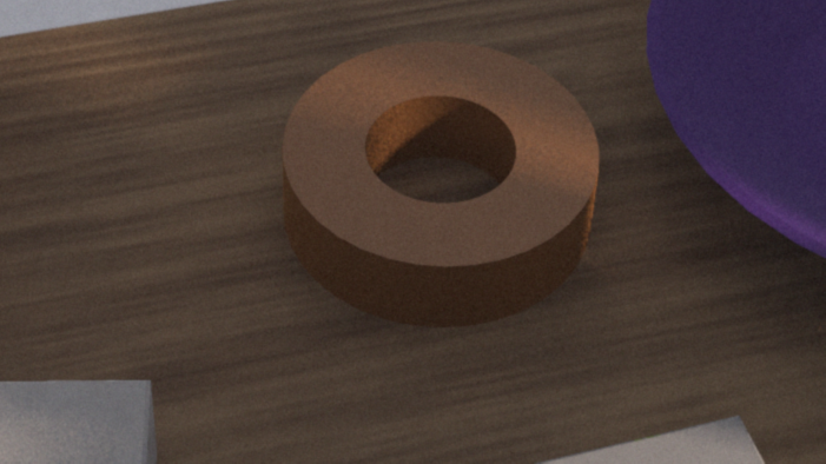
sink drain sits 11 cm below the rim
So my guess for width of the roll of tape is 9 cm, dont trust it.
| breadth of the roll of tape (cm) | 6.5 |
